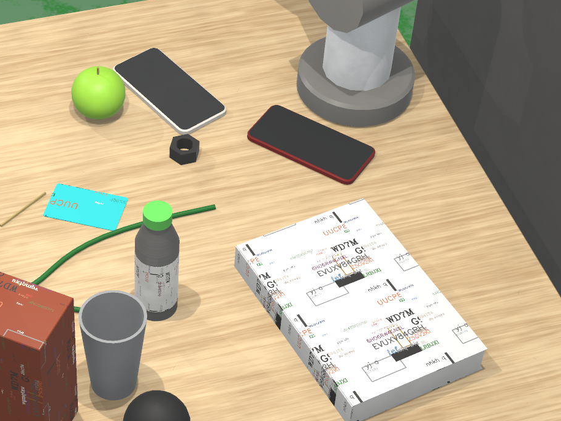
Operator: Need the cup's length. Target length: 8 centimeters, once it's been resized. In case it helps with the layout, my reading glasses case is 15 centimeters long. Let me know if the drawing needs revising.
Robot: I'd say 11 centimeters.
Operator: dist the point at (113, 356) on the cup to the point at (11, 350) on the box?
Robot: 13 centimeters
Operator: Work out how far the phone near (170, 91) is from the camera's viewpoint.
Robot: 189 centimeters or so.
